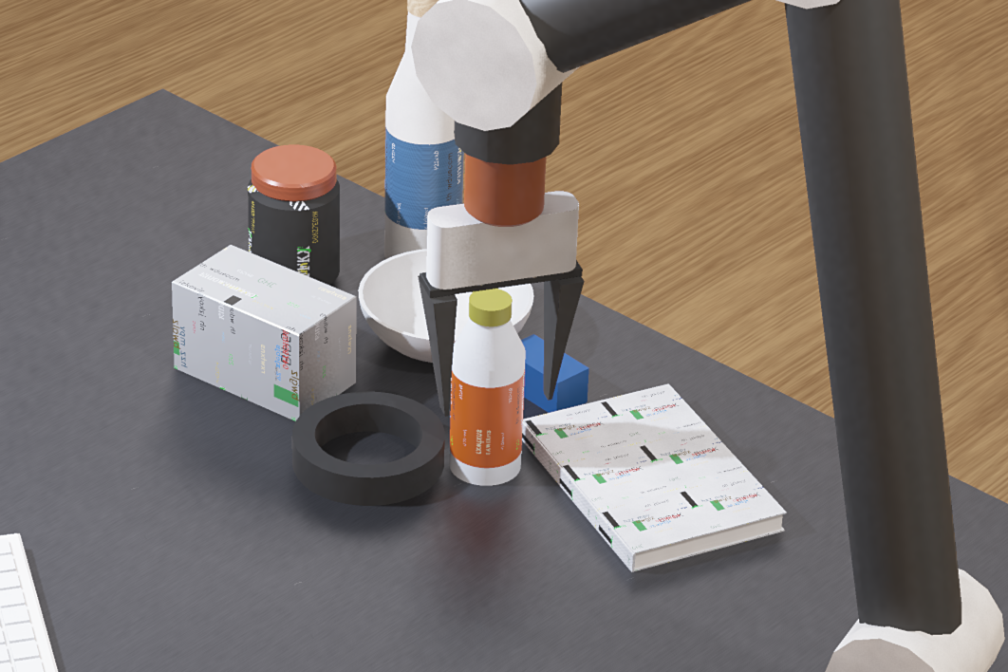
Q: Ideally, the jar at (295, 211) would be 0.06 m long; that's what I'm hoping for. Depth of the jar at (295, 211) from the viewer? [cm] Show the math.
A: Actual size ≈ 9.5 cm
Edge pixels: (293, 145), (293, 270)
Apparent size = 270 − 145 = 125 px
Focal length ≈ 3270 px
Distance = focal length × actual size ÷ apparent size = 3270 × 9.5 ÷ 125 = 248.5 cm
